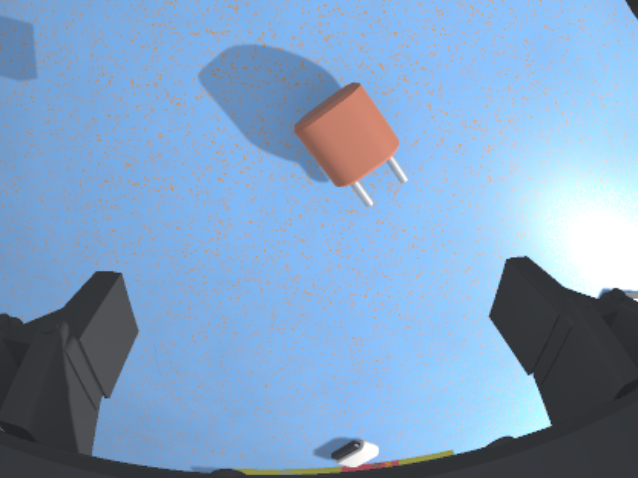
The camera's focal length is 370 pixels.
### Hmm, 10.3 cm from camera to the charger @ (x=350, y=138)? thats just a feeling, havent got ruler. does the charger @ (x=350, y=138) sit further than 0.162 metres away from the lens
no

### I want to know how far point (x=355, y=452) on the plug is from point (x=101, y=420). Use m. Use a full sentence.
As the crow flies, point (x=355, y=452) on the plug to point (x=101, y=420) is 0.22 metres.

